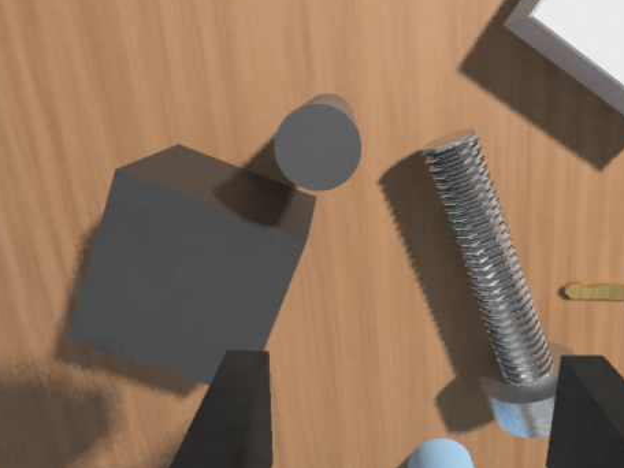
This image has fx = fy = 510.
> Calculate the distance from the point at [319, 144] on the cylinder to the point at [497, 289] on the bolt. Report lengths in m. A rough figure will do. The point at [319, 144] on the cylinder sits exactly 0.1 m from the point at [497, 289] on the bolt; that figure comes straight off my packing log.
0.1 m.
